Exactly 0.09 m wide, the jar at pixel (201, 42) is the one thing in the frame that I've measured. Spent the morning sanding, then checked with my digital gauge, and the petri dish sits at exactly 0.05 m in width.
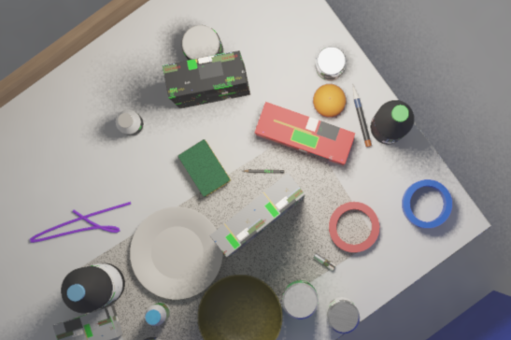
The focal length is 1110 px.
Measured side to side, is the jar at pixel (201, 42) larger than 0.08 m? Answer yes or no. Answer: Yes.
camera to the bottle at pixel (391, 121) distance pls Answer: The depth is 2.45 m.
